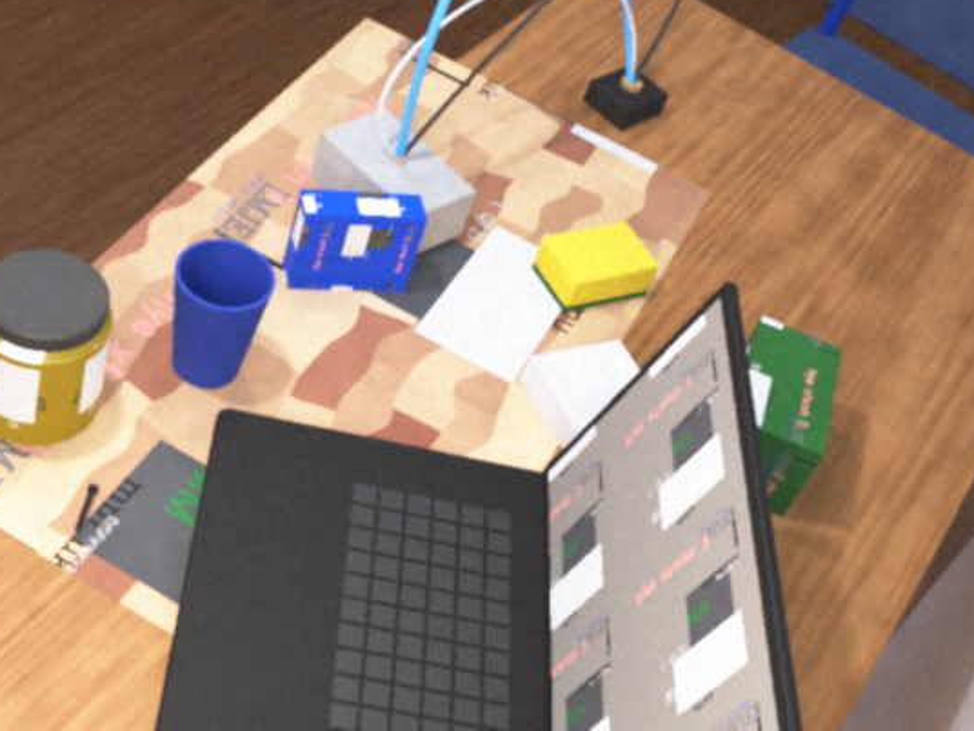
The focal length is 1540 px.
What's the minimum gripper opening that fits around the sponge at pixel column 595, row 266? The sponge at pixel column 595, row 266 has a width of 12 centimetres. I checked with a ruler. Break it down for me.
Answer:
Physical size = 12.0 cm, as given
There's nothing to calculate: the width is 12.0 cm.
